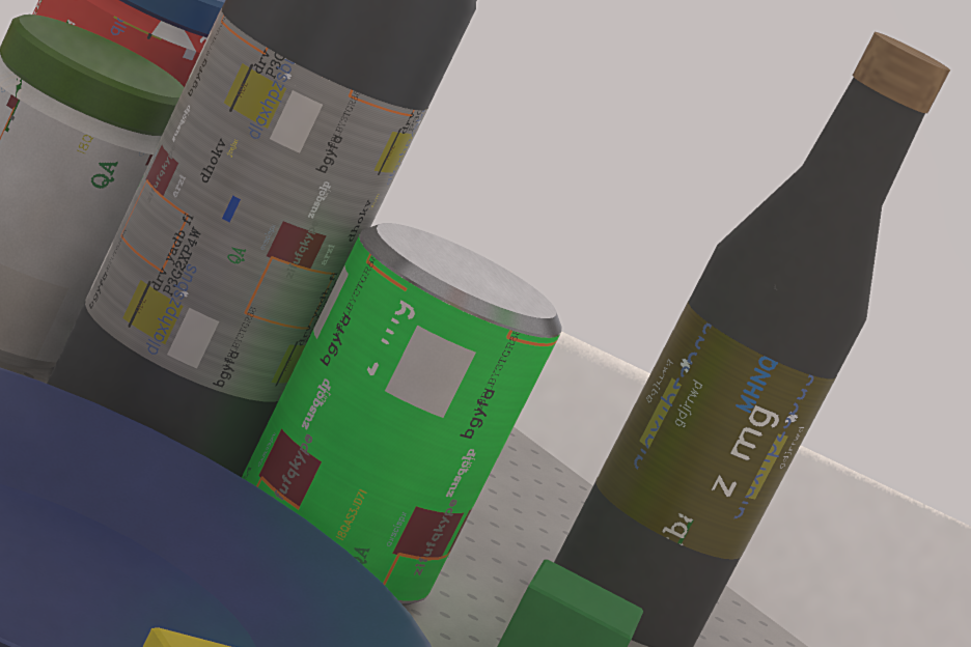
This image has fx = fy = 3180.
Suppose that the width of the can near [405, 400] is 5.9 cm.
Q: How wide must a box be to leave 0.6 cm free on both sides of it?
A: 7.1 cm.
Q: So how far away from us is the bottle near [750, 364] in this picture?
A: ~91.1 cm.
